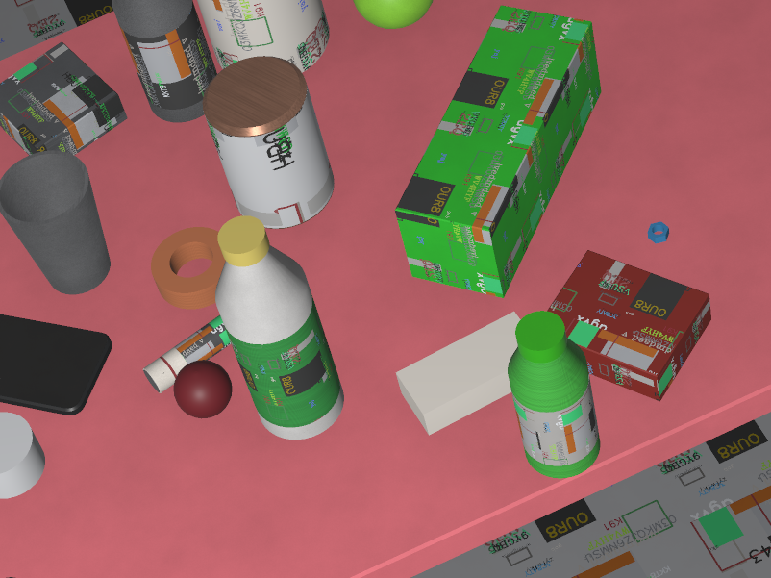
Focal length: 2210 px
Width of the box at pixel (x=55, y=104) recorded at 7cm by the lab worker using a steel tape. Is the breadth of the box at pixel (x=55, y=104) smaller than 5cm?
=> no
